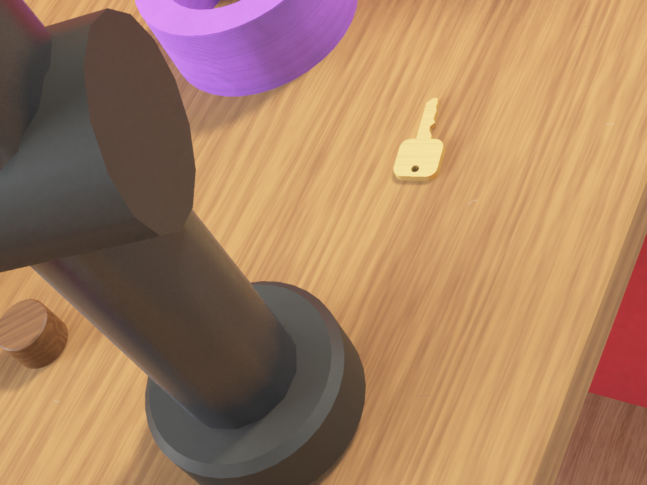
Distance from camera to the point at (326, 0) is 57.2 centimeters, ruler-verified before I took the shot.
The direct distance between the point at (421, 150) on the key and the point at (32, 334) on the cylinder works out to 20.7 centimeters.
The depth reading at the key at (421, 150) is 52.5 centimeters.
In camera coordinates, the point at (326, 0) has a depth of 57.2 centimeters.
